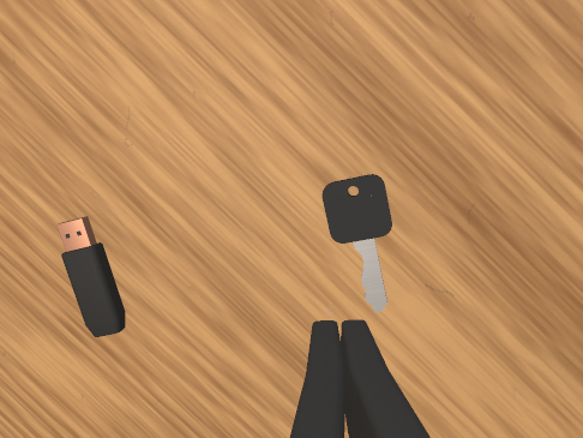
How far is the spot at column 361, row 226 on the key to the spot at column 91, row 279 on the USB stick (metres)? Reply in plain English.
That's roughly 0.11m.
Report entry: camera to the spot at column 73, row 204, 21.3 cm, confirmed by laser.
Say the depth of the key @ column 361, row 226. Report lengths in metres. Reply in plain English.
That's 0.191m.
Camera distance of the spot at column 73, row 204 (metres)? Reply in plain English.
The camera is 0.213m from the spot at column 73, row 204.
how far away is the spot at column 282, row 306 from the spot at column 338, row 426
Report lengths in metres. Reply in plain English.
0.122m
